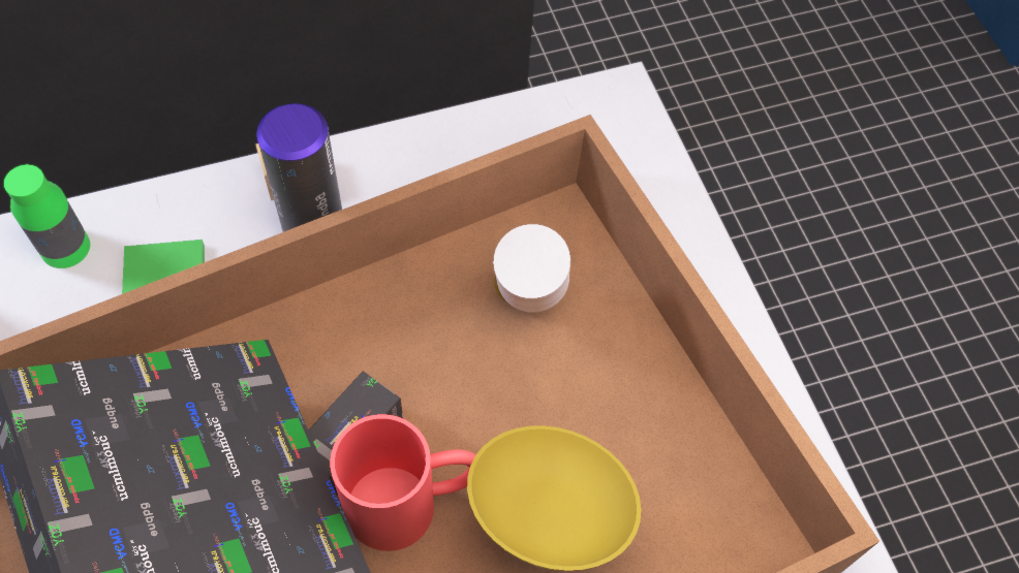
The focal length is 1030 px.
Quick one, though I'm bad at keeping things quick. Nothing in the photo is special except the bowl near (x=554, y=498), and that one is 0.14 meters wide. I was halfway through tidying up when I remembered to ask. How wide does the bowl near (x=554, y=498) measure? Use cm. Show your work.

Actual size = 14.0 cm (from the question)
No estimate is needed, so the answer is 14.0 cm.
